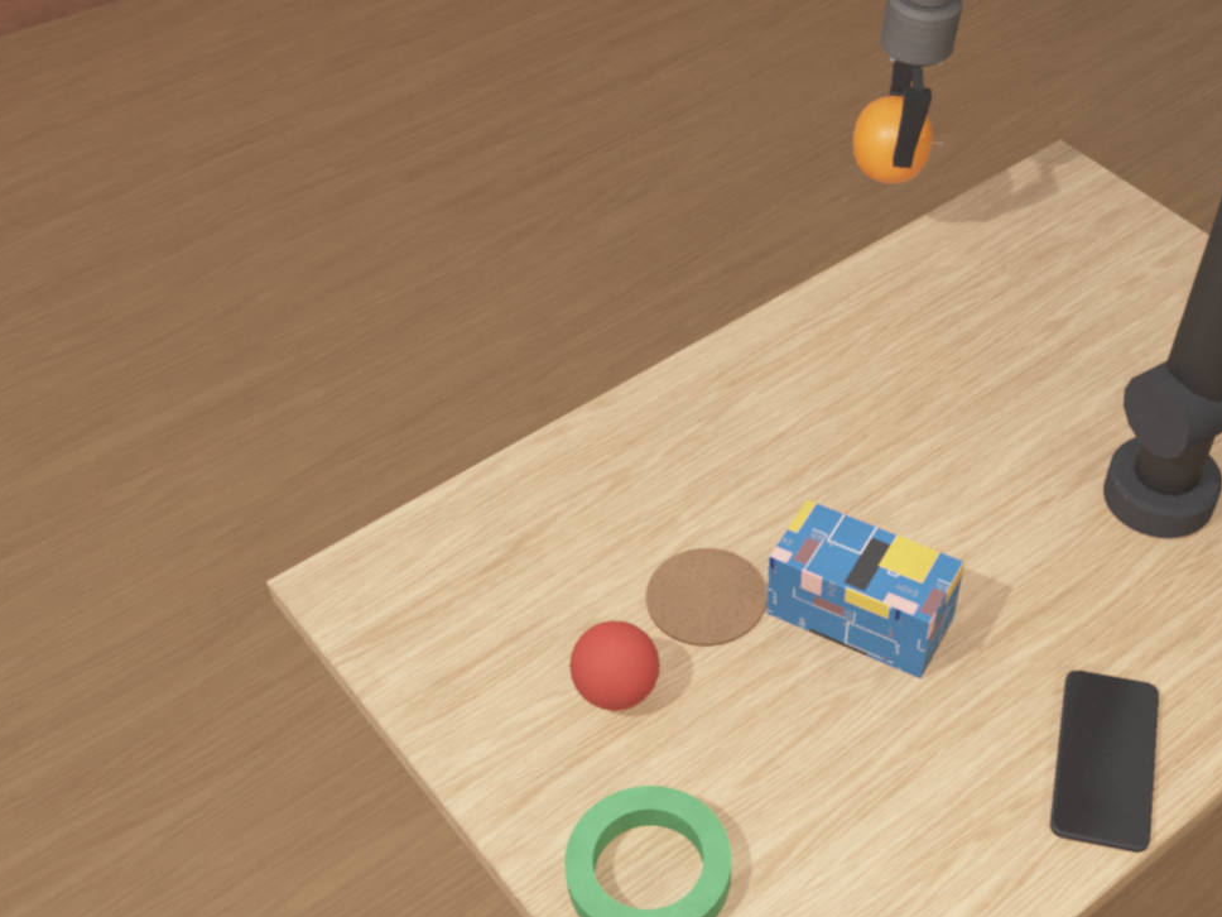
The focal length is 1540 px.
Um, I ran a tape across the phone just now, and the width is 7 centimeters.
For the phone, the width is 7 centimeters.
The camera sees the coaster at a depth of 121.2 centimeters.
